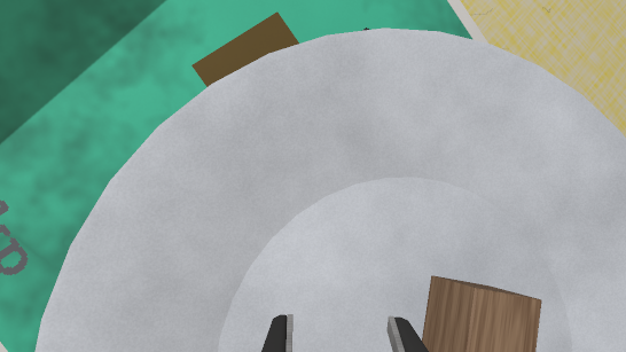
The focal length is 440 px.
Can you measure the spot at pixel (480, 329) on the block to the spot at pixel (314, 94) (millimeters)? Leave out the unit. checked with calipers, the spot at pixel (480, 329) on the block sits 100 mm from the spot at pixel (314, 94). 100
